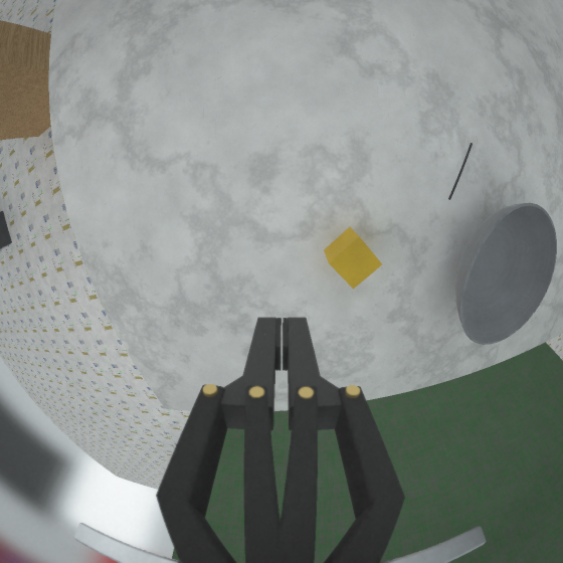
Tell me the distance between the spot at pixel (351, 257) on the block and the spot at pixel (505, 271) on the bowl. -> Around 24.2 cm.
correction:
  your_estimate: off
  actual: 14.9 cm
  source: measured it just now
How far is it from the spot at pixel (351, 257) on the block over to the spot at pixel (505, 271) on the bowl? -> That's given as 14.9 cm.
